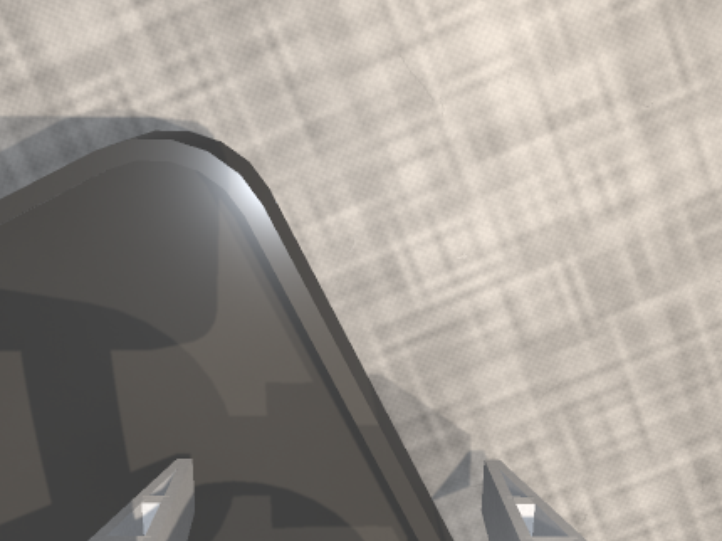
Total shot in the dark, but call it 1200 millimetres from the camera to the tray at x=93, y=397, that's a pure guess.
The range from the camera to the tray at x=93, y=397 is 177 millimetres.
